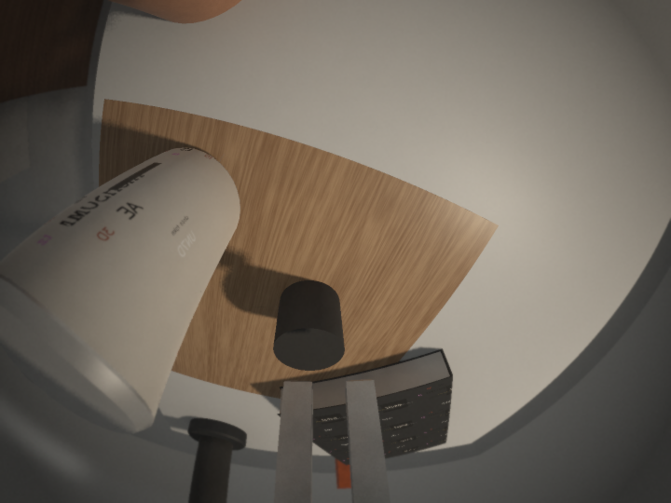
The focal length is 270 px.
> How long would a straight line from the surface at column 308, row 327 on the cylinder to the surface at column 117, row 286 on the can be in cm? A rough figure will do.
10
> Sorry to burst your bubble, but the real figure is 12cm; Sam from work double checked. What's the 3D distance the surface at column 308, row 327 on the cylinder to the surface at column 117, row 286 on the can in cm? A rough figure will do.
12
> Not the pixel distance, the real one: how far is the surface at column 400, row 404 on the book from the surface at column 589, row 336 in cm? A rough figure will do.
38
